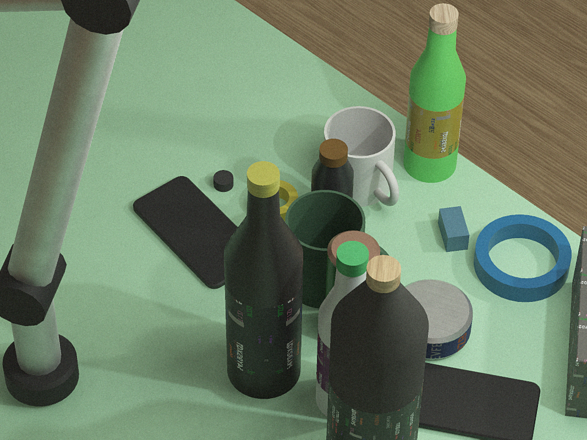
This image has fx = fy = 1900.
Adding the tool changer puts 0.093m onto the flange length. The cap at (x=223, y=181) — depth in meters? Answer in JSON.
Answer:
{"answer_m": 2.11}
